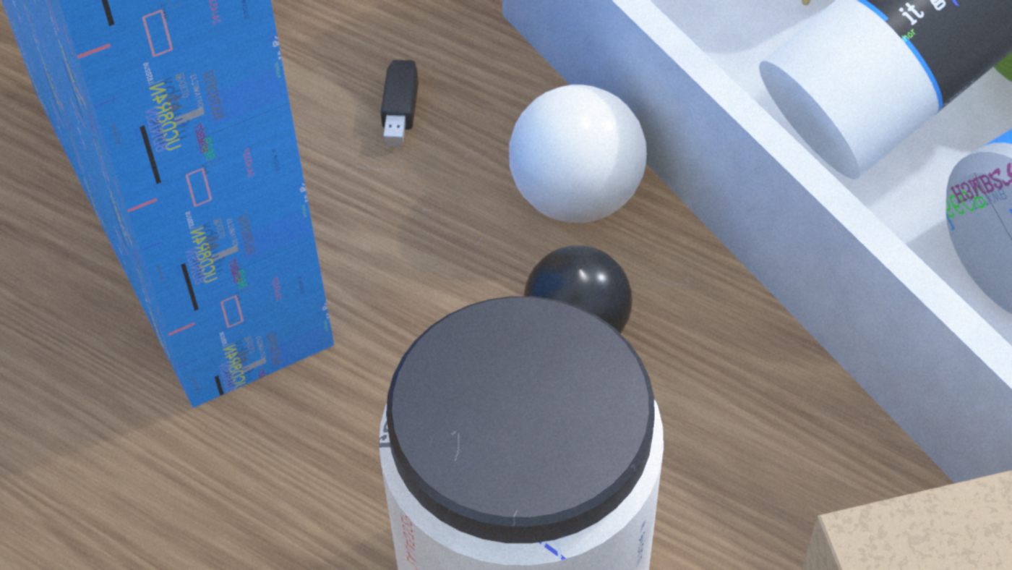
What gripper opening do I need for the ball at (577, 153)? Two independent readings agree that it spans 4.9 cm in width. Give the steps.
Real size ≈ 4.9 cm (as stated)
No estimate is needed, so the answer is 4.9 cm.
